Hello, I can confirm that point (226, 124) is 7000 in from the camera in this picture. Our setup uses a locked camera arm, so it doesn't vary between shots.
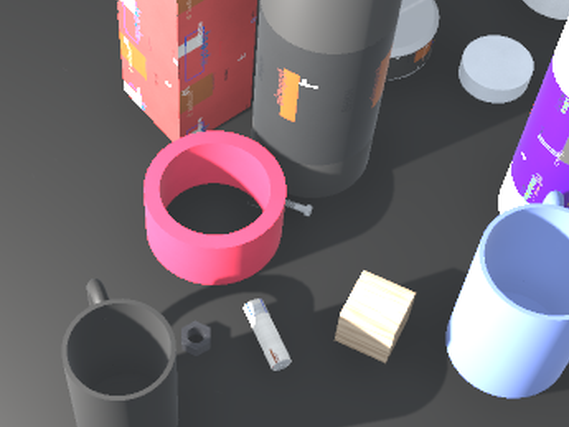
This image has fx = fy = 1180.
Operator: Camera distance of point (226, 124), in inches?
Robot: I think there's been a mix-up: it looks like 35.5 in, not 7000 in.
